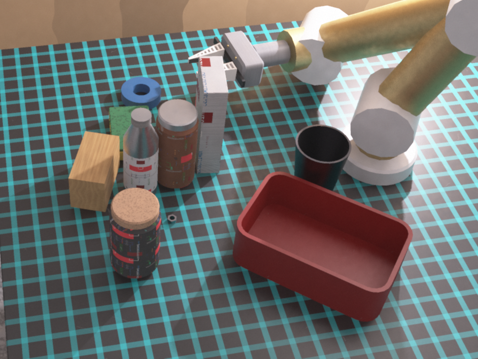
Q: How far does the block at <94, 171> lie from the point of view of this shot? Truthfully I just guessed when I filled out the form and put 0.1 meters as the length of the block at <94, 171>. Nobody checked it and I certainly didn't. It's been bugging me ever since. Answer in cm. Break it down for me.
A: Actual size ≈ 12.3 cm
Opposite edges: (83, 208), (105, 134)
Apparent size = √((105 - 83)² + (208 - 134)²) = 77 px
Focal length ≈ 800 px
Distance = focal length × actual size / apparent size = 800 × 12.3 / 77 = 127.8 cm
